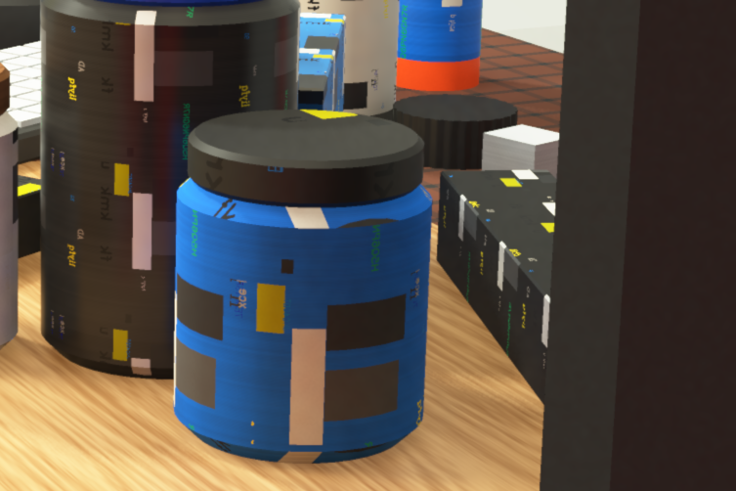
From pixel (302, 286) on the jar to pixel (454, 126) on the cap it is 16 inches.
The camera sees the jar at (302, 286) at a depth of 34 inches.
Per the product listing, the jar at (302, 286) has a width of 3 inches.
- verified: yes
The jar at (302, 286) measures 3 inches across.
